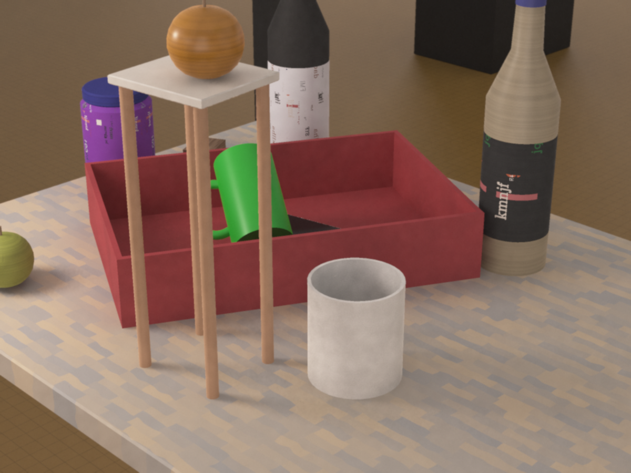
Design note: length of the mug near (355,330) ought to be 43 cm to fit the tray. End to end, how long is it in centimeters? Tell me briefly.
It measures roughly 12.9 cm.

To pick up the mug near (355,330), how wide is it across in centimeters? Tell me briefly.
8.4 cm or so.

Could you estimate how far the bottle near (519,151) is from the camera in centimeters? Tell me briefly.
119.2 cm or so.

